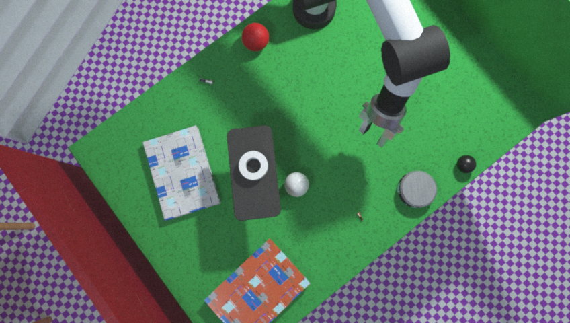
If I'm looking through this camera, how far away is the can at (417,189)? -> about 978 millimeters
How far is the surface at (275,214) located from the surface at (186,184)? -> about 247 millimeters
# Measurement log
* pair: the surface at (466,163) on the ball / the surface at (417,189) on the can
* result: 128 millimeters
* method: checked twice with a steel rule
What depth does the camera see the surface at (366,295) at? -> about 1700 millimeters
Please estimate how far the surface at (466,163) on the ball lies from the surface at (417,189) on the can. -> 128 millimeters
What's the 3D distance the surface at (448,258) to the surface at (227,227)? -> about 1095 millimeters
